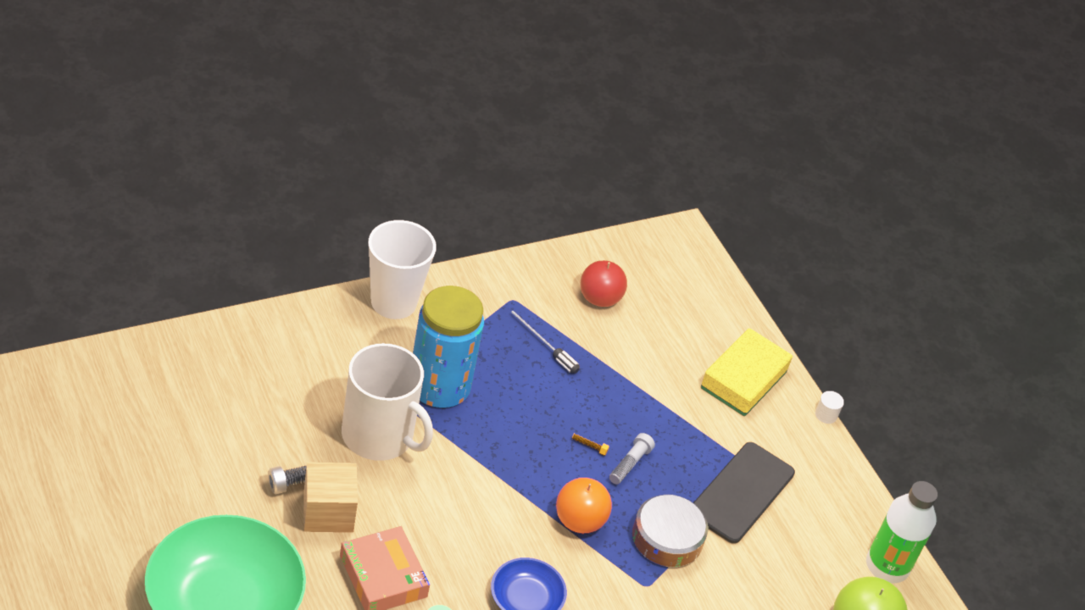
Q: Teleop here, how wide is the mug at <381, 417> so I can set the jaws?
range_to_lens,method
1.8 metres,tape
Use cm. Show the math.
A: Distance = 180.0 cm, as given
Edges: (344, 408), (419, 395)
Apparent size = √((419 − 344)² + (408 − 395)²) = 76 px
Focal length ≈ 1860 px
Physical size = distance × apparent size ÷ focal length = 180.0 × 76 ÷ 1860 = 7.4 cm
